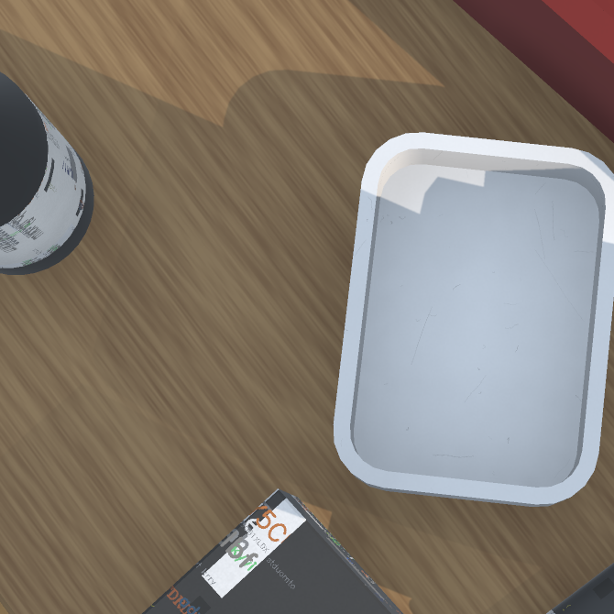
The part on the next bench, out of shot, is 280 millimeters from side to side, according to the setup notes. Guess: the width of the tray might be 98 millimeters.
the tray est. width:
82 millimeters.
